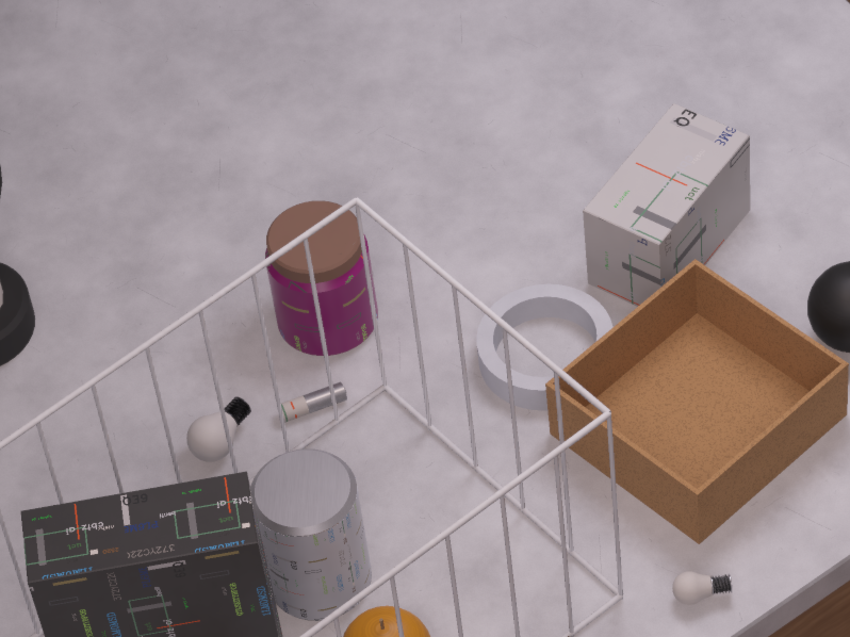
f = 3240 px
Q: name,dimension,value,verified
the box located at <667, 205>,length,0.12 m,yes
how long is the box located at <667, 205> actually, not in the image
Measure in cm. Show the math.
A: Actual size = 12.0 cm, as given
No estimate is needed, so the answer is 12.0 cm.
